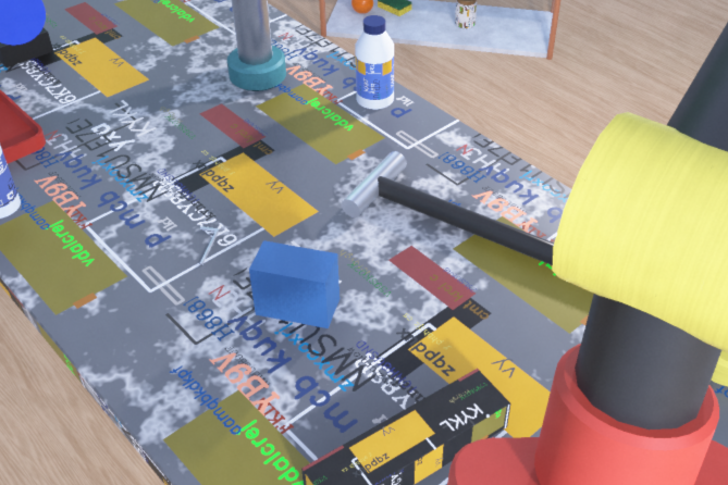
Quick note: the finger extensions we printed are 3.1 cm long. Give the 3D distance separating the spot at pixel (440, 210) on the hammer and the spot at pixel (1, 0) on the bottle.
Approx. 51.8 cm.

